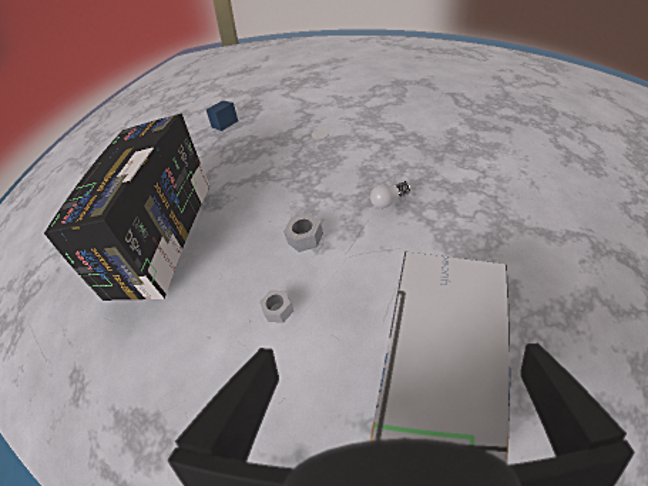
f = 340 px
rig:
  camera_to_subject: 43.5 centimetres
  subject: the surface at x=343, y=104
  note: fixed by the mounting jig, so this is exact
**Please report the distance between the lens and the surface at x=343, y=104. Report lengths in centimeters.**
43.5 centimetres

